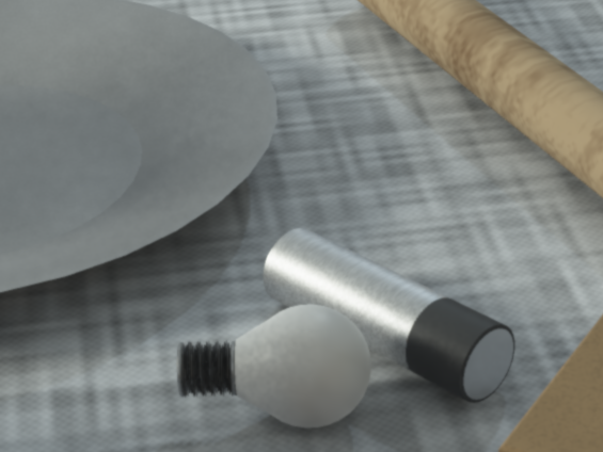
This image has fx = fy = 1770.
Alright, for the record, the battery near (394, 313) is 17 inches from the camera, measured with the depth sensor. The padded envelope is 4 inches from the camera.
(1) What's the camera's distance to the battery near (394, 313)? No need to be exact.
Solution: 17 inches.
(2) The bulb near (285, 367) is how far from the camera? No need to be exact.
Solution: 16 inches.
